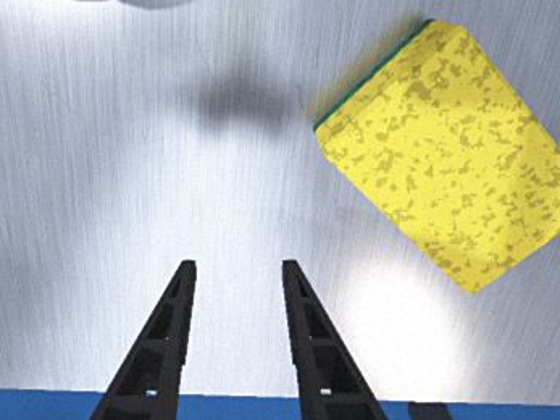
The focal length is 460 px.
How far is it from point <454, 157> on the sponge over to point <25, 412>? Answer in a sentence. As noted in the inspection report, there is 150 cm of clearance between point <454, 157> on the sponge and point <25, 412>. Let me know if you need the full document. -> A string stretched from point <454, 157> on the sponge to point <25, 412> would measure 150 cm.
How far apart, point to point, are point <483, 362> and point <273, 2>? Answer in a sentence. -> The vector from point <483, 362> to point <273, 2> has a length of 20.2 cm.
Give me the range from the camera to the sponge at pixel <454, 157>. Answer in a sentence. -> In camera coordinates, the sponge at pixel <454, 157> has a depth of 16.2 cm.
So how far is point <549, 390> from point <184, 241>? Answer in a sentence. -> Measured in 3D, the distance from point <549, 390> to point <184, 241> is 20.8 cm.
